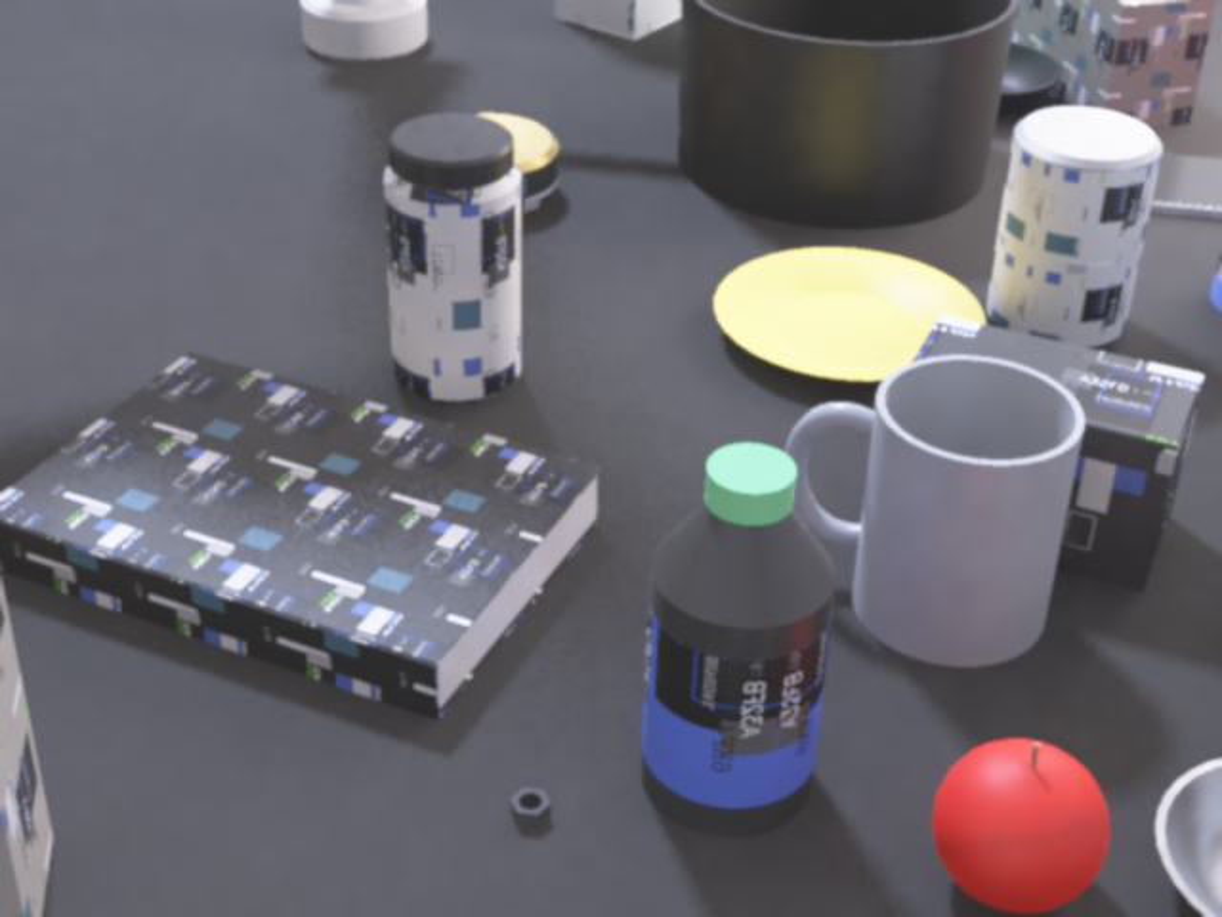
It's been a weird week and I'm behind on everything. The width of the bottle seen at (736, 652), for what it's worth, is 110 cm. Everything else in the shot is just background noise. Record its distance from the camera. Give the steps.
110 cm can't be right, so I'll go by the picture.
Physical size: about 6.3 cm
Opposite edges: (648, 631), (828, 650)
Size in the image = sqrt((828 - 648)^2 + (650 - 631)^2) = 181 px
Focal length: about 1830 px
Depth = focal length * physical size / size in the image = 1830 * 6.3 / 181 = 63.7 cm
